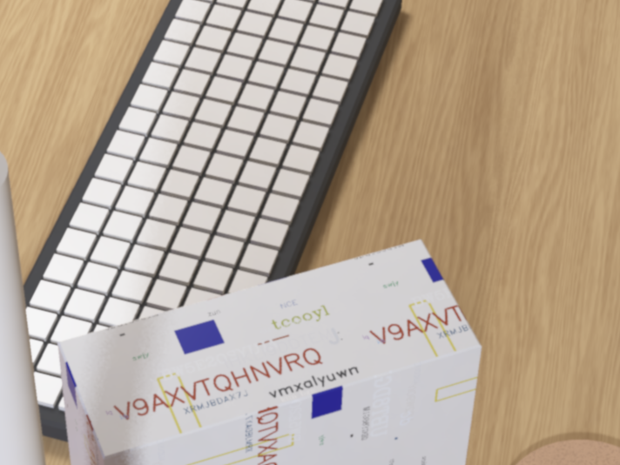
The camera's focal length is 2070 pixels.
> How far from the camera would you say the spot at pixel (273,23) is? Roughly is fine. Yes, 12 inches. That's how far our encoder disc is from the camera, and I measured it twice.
48 inches
